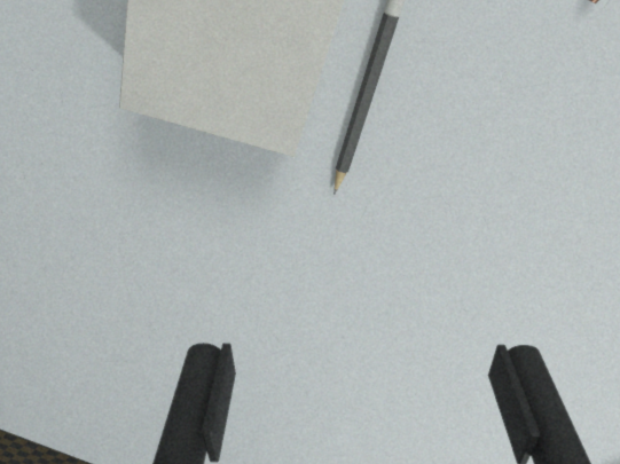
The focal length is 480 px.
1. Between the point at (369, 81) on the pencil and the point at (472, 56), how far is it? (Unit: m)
0.071 m.
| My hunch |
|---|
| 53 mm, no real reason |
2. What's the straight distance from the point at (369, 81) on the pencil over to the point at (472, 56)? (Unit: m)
0.071 m.
